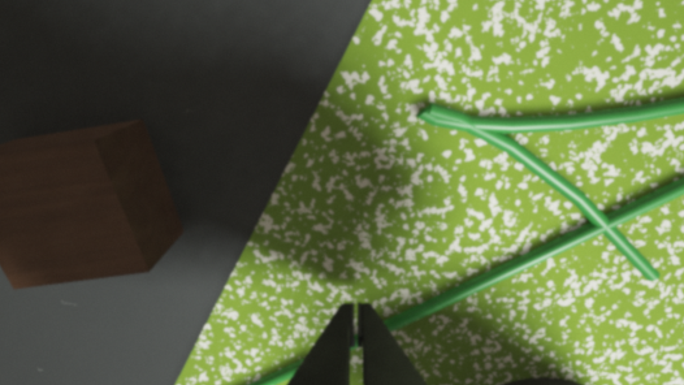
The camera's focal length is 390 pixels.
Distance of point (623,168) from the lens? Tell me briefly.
The camera is 11.9 centimeters from point (623,168).
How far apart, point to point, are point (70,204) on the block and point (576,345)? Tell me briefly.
Straight line: 17.6 centimeters.
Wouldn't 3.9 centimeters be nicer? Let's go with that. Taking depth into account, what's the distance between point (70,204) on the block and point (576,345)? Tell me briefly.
~17.6 centimeters
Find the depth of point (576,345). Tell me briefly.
Looks like 14.7 centimeters.
